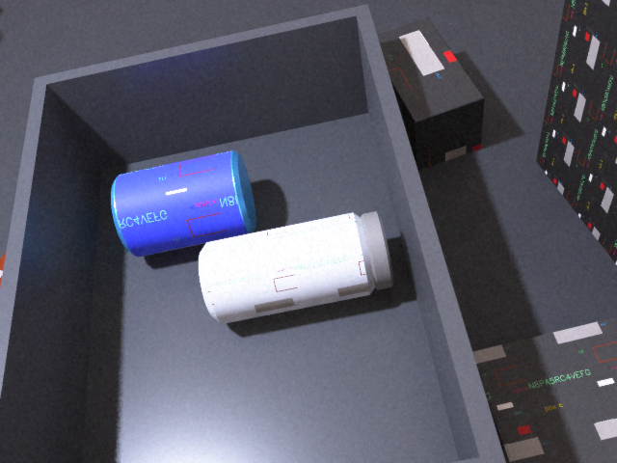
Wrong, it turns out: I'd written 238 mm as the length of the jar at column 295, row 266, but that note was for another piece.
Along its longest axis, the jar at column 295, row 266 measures 144 mm.
